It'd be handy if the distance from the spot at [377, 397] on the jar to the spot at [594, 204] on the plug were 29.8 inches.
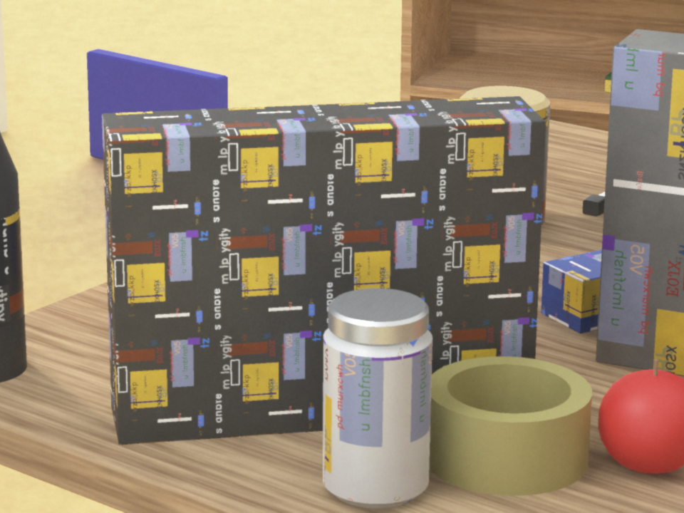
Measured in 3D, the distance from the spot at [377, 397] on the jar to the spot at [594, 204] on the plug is 23.1 inches.
